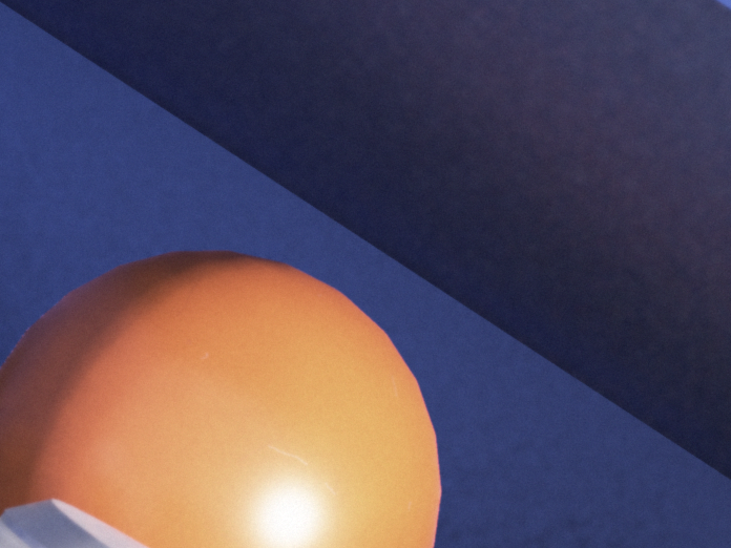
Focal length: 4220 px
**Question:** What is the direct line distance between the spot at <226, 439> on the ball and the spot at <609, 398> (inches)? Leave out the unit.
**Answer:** 6.4

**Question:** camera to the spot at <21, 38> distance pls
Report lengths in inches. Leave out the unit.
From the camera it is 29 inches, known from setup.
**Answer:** 29

